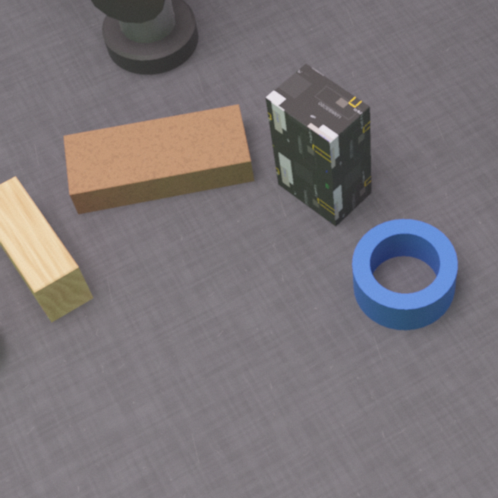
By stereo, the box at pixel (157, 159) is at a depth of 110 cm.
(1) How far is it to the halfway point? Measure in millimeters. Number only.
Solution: 550
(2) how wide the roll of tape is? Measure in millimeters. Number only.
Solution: 99
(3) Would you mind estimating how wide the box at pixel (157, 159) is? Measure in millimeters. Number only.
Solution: 84
